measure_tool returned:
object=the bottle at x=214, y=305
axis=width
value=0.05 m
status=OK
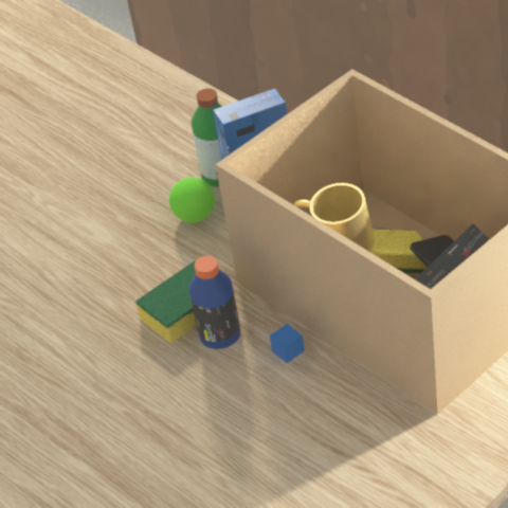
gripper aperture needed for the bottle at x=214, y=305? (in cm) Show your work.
Real span ~ 5.0 cm (your figure)
So the width is 5.0 cm.
